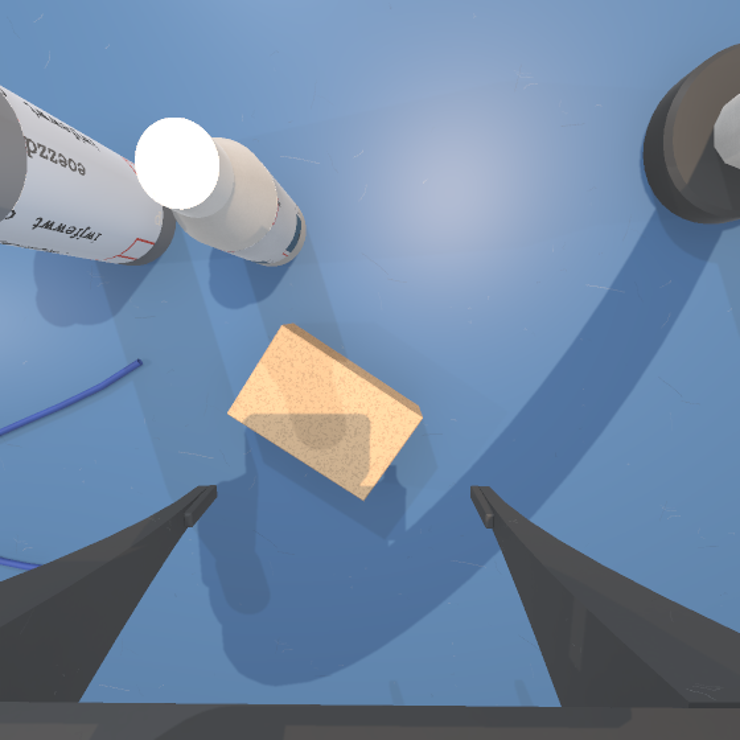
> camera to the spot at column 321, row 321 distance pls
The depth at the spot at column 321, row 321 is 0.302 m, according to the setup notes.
0.302 m
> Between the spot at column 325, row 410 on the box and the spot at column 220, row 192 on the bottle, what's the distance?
0.154 m
